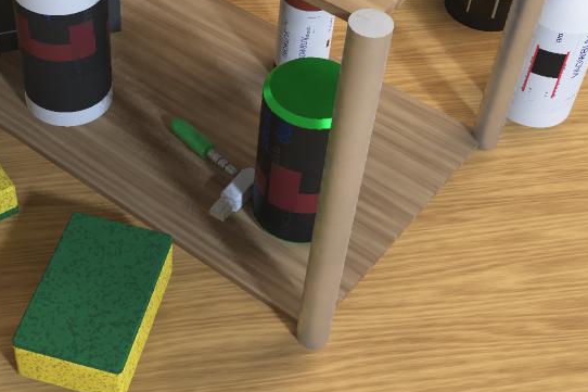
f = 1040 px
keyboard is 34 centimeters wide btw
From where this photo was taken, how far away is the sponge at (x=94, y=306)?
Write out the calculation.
Actual size: about 11.4 cm
Endpoints: (62, 385), (122, 224)
Apparent size = sqrt((122 - 62)^2 + (385 - 224)^2) = 172 px
Distance = focal length * actual size / apparent size = 1040 * 11.4 / 172 = 68.9 cm
